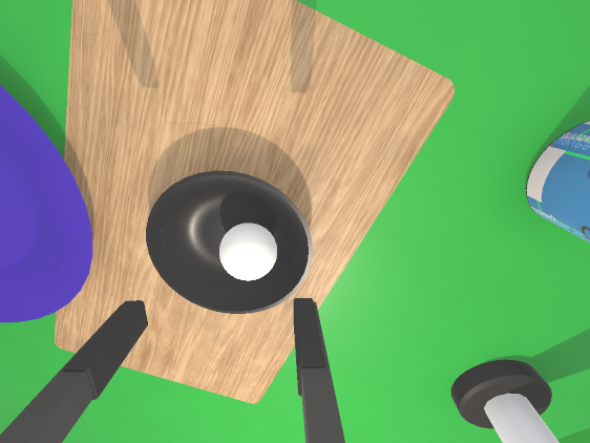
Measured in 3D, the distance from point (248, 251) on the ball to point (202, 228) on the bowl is 2.4 inches.
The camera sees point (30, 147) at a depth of 7.4 inches.
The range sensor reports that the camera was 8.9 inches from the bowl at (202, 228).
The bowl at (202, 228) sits 8.9 inches from the camera.
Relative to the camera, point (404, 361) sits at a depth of 11.9 inches.
